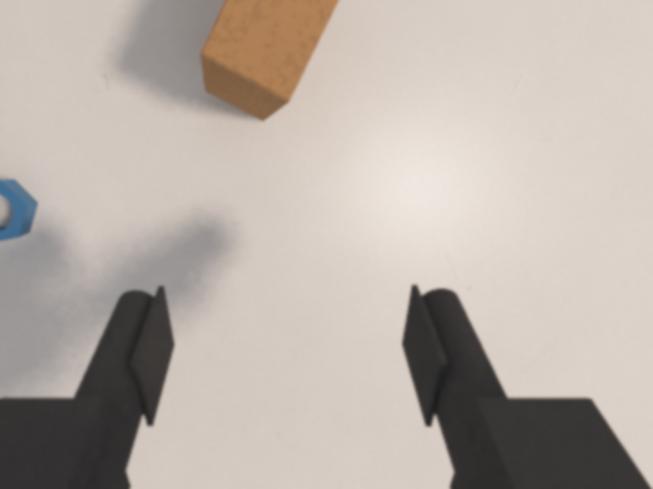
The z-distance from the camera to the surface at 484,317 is 270 mm.
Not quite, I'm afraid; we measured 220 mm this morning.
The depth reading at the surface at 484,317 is 220 mm.
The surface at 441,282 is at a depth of 212 mm.
